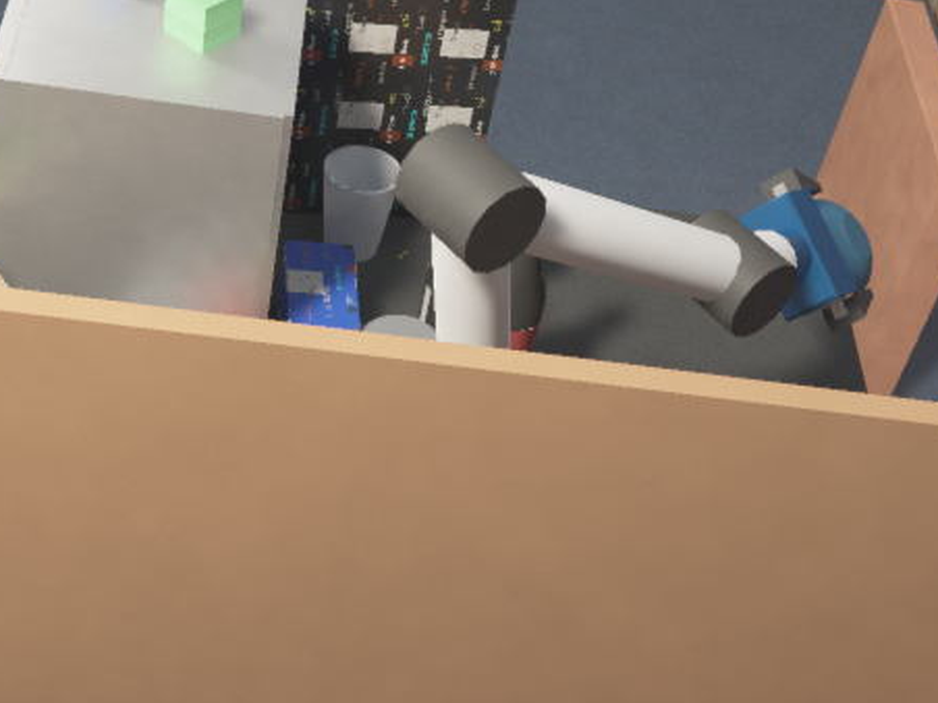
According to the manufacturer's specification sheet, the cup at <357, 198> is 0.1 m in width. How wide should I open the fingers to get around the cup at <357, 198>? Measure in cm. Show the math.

Real span = 10.0 cm (given)
There's nothing to calculate: the width is 10.0 cm.
